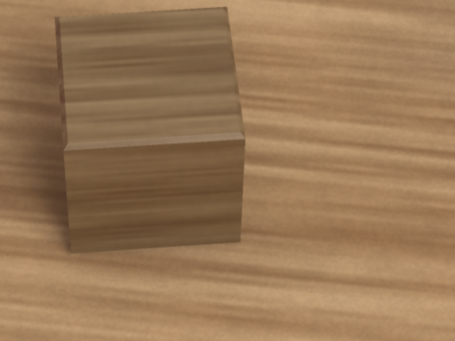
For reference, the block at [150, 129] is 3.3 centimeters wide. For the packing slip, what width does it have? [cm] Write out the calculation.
Real size = 3.3 cm (from the question)
No estimate is needed, so the answer is 3.3 cm.
